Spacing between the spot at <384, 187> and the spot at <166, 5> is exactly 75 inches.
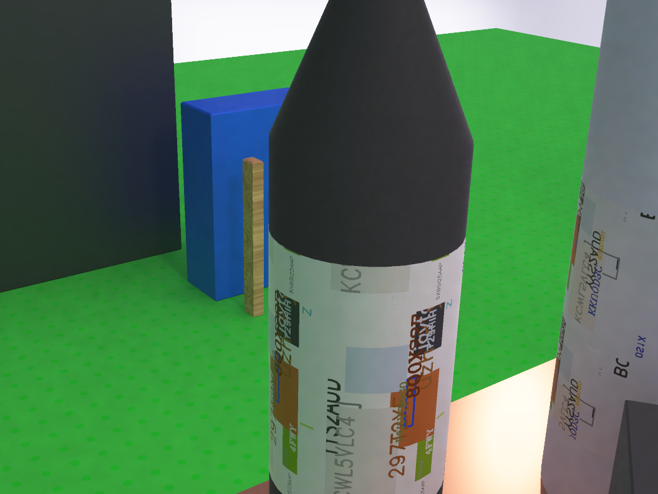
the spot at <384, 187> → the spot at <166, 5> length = 75 inches
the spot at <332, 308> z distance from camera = 11.1 inches
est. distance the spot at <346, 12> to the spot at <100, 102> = 73.2 inches
